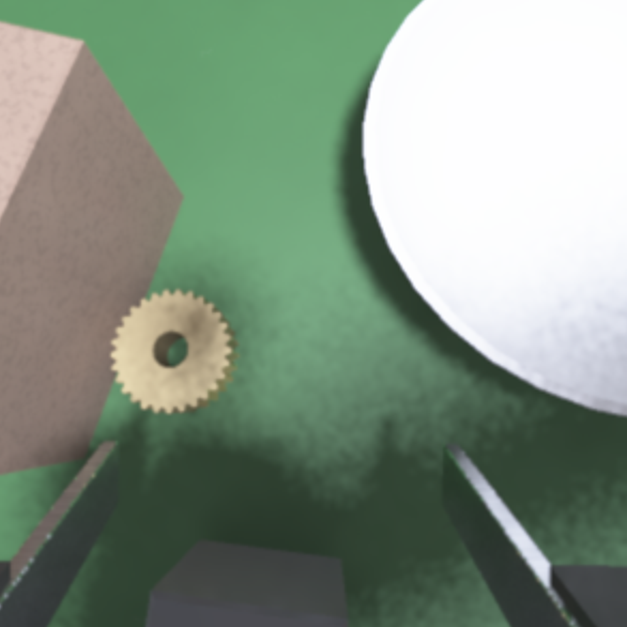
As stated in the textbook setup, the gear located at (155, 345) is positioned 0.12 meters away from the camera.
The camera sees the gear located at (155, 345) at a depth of 0.12 meters.
